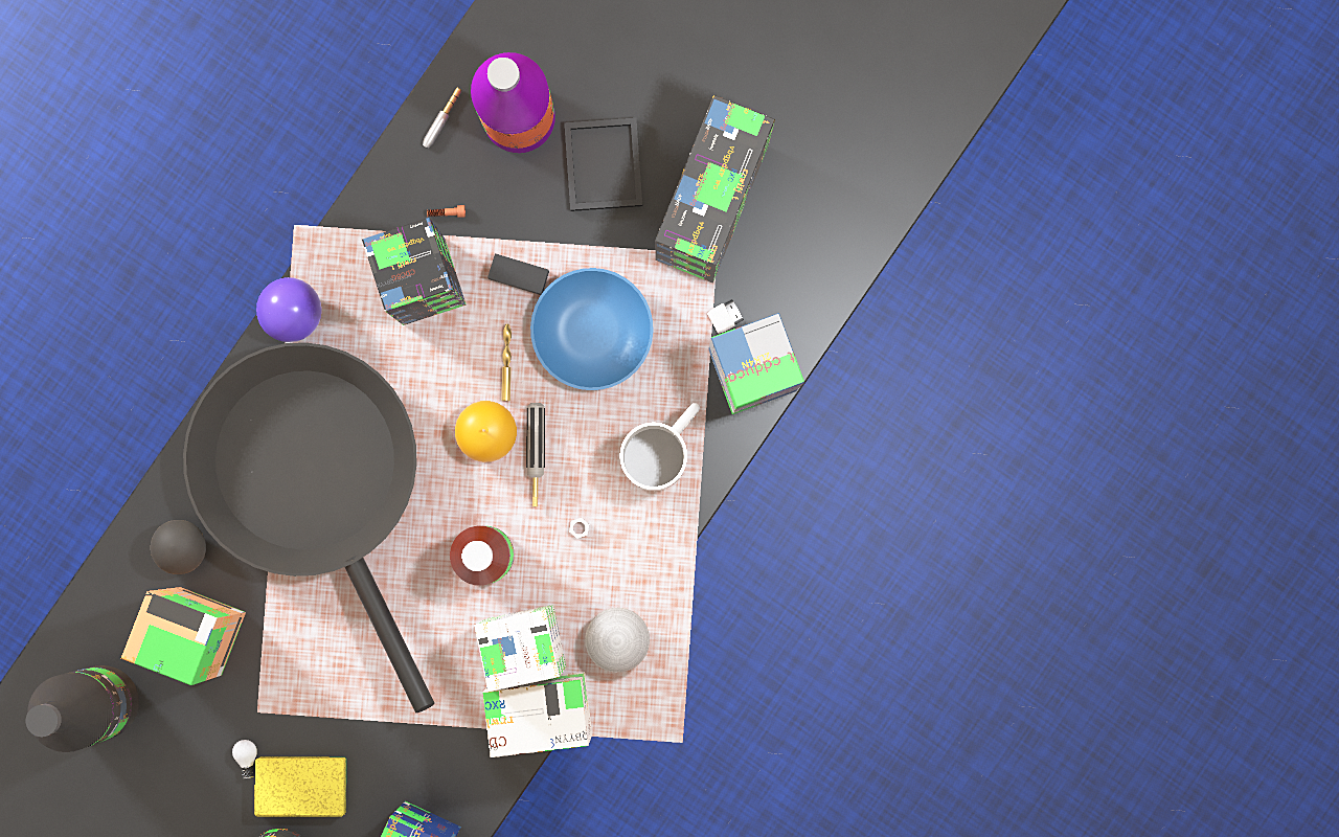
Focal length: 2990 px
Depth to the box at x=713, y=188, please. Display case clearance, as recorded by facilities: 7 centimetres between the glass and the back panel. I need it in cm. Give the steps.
True span ~ 6.7 cm
Edges: (681, 175), (745, 201)
Span in the image = sqrt((745 - 681)**2 + (201 - 175)**2) = 69 px
Depth = focal length * true span / span in the image = 2990 * 6.7 / 69 = 290.3 cm
